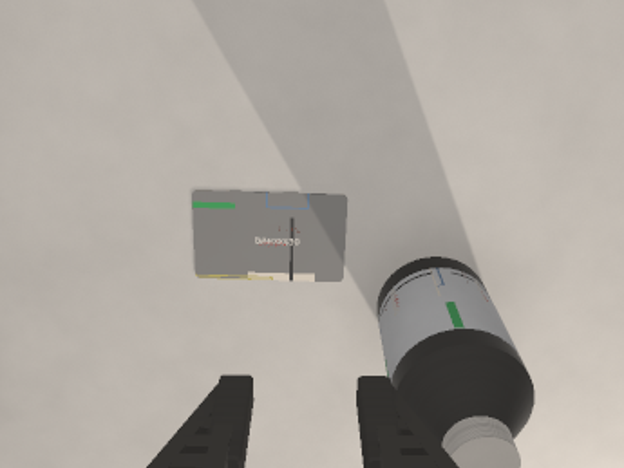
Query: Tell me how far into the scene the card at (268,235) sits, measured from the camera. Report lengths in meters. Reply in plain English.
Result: Roughly 0.375 m.
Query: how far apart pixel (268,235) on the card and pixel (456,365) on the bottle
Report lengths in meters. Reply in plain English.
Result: Somewhere around 0.135 m.
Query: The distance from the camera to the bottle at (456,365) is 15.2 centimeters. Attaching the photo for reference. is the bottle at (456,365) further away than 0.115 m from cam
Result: yes
